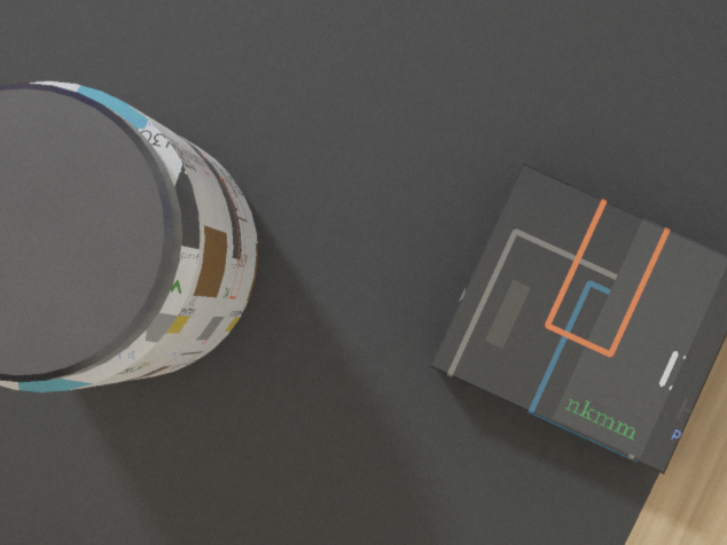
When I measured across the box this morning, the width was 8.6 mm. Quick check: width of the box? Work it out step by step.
8.6 mm can't be right, so I'll go by the picture.
Distance from the camera ≈ 46.2 cm
Edge pixels: (476, 265), (709, 371)
Size in pixels = √((709 − 476)² + (371 − 265)²) = 256 px
Focal length ≈ 1380 px
True size = distance from the camera × size in pixels ÷ focal length = 46.2 × 256 ÷ 1380 = 8.6 cm
